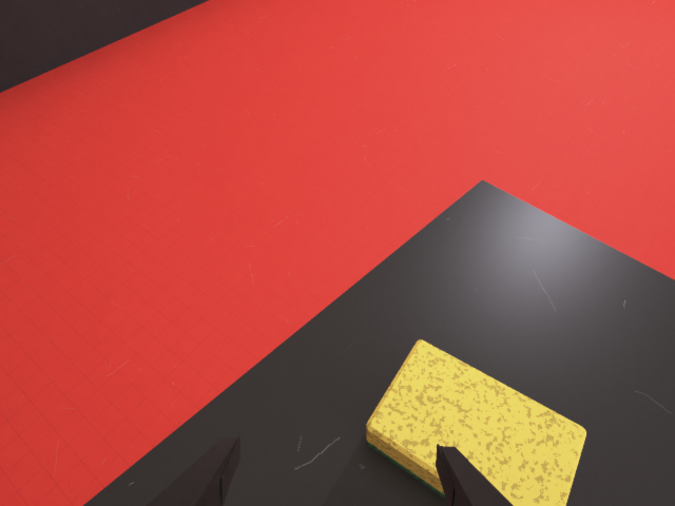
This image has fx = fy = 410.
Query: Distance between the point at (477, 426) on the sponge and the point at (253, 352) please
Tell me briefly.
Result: That's roughly 0.143 metres.
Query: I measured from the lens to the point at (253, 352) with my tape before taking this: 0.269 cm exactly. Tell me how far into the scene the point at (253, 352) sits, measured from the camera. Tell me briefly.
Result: That 0.269 cm doesn't fit this picture. I'd estimate 0.269 metres.
